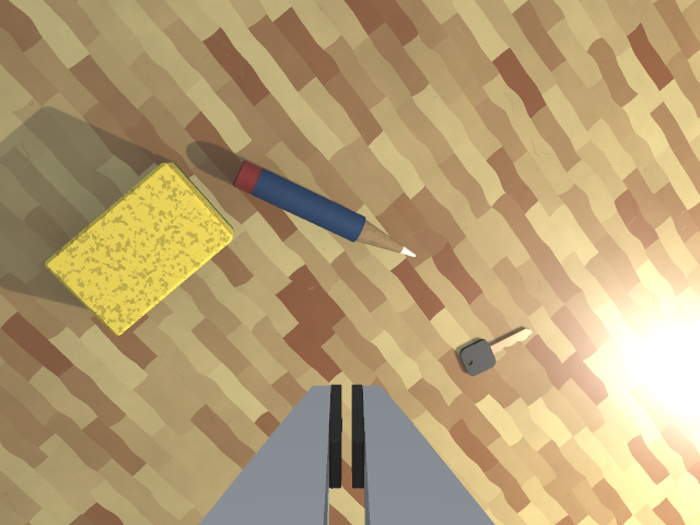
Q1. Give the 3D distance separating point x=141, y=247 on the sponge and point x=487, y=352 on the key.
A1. 25.3 centimeters.

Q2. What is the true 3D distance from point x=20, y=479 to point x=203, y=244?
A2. 21.4 centimeters.

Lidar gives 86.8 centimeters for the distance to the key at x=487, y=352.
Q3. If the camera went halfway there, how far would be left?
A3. 43.4 centimeters.

